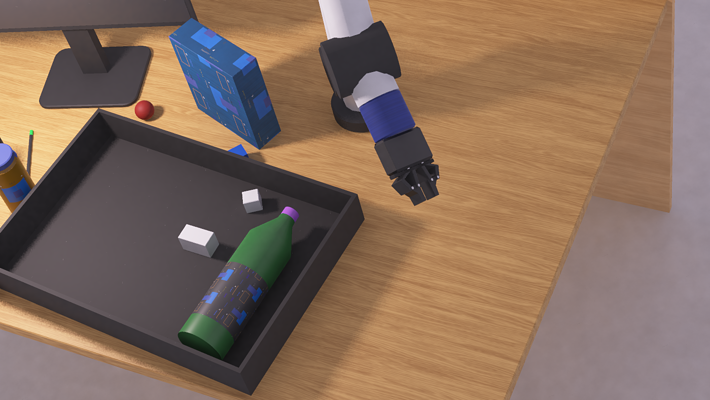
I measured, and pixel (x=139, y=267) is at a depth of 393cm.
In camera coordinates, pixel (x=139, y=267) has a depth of 393cm.
